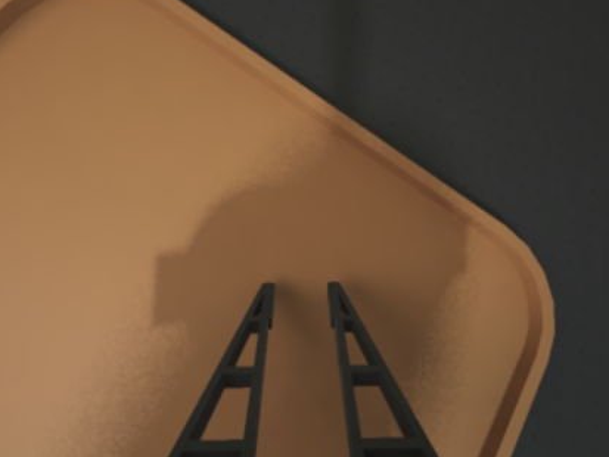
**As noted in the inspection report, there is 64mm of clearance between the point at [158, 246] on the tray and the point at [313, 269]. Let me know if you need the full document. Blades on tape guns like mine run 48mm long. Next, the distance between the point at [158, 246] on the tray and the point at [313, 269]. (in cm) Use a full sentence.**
The Euclidean distance from the point at [158, 246] on the tray to the point at [313, 269] measures 6.4 cm.

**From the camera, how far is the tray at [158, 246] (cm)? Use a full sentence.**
The z-distance from the camera to the tray at [158, 246] is 13.9 cm.

